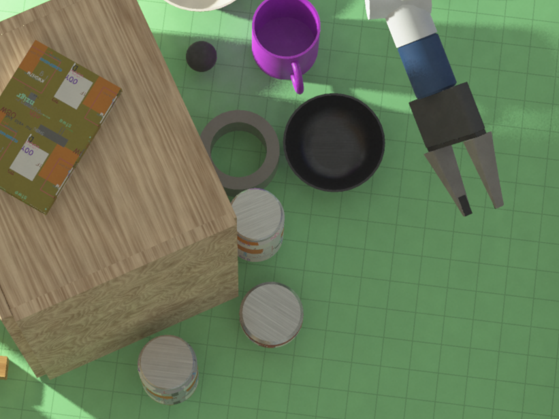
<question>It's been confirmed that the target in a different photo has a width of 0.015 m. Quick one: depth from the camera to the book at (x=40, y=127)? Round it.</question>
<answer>2.7 m.</answer>
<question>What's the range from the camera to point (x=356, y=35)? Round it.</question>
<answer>3.3 m.</answer>
